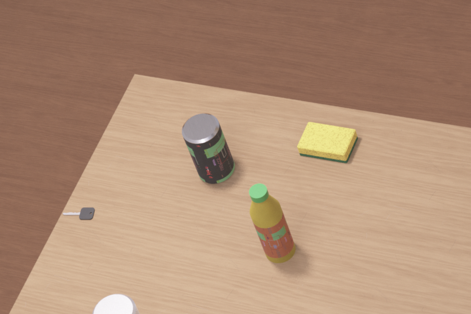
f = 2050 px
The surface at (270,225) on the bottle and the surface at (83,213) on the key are 0.4 metres apart.
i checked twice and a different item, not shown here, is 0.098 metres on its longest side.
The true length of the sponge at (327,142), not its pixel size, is 0.1 metres.
